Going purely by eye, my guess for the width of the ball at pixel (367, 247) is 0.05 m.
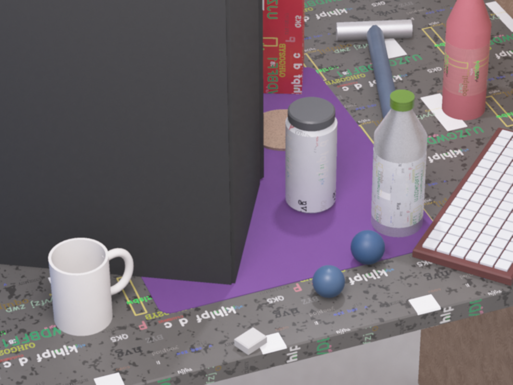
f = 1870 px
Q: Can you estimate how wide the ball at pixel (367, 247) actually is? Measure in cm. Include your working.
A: Depth ≈ 231.0 cm
Endpoints: (350, 247), (384, 247)
Size in the image = 384 − 350 = 34 px
Physical size = depth × size in the image / focal length = 231.0 × 34 / 1870 = 4.2 cm
